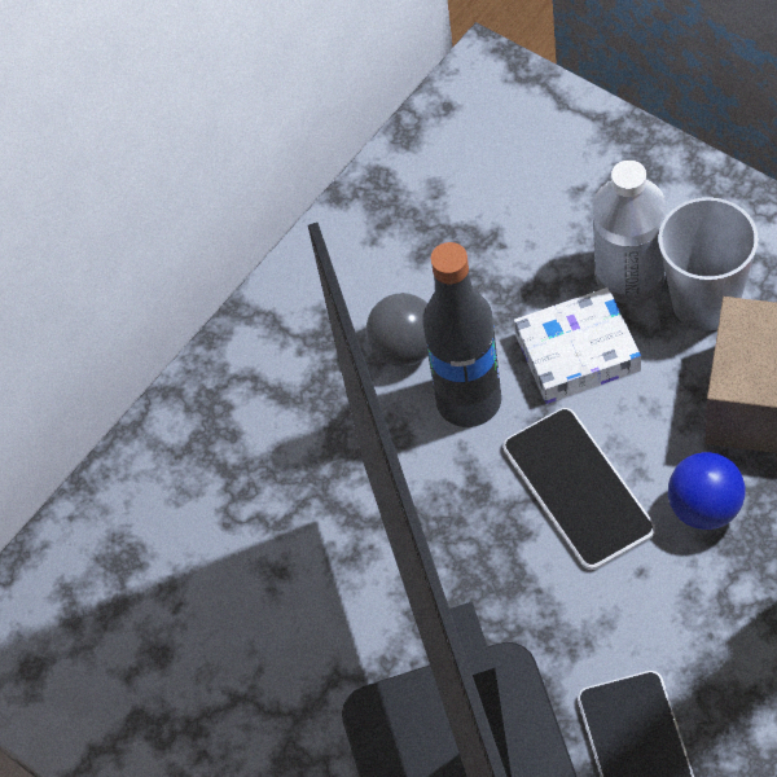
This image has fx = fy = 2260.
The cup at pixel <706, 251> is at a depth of 2.1 m.
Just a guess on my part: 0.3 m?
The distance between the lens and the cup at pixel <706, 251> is 2.1 m.
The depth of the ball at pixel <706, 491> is 1.9 m.
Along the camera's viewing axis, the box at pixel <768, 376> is 1.9 m out.
